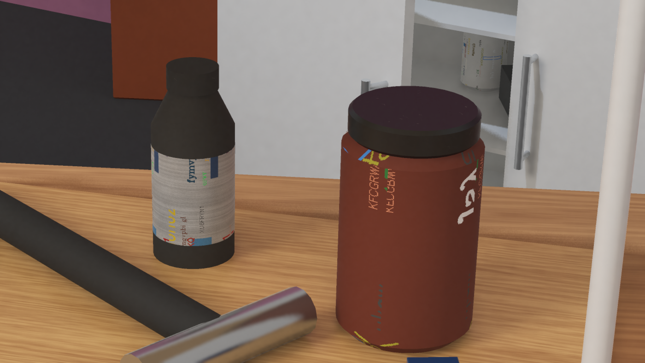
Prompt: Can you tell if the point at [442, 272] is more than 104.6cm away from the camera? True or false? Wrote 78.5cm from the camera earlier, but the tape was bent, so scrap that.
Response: False.

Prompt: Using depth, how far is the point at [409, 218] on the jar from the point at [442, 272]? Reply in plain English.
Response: About 3.8cm.

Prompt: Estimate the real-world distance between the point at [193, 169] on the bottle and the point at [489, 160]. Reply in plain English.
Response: Close to 151.2cm.

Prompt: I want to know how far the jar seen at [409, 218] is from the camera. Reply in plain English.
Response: Somewhere near 77.9cm.

